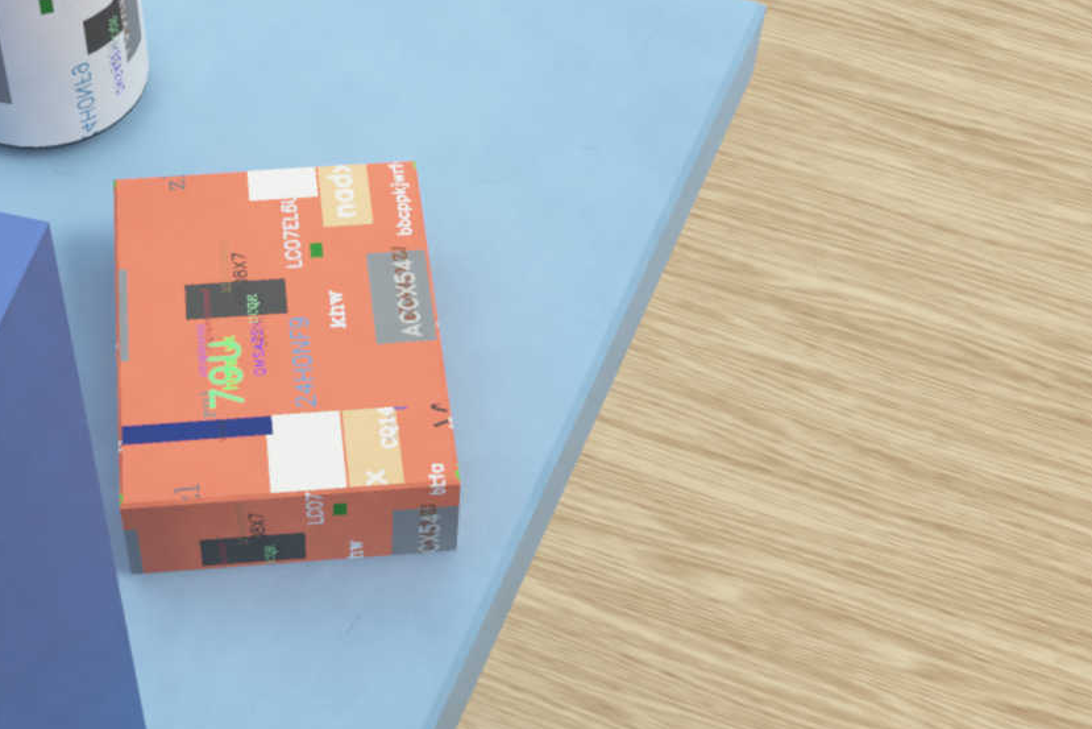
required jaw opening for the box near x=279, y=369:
0.069 m
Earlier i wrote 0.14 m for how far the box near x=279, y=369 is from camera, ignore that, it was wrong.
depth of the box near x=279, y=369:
0.424 m
